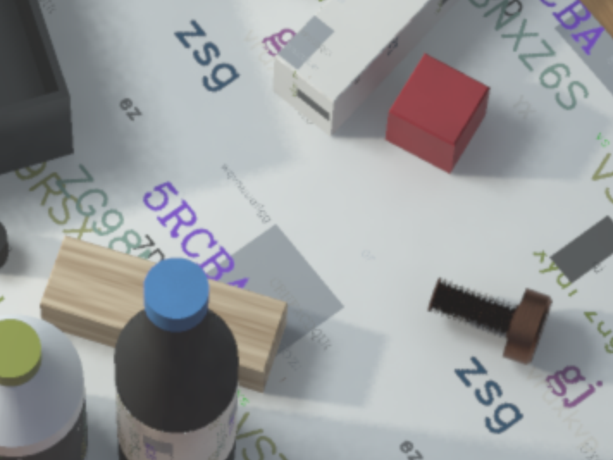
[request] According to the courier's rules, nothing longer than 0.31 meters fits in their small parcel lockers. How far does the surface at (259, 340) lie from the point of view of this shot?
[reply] Approx. 1.94 meters.
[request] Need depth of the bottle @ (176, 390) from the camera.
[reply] Approx. 1.8 meters.
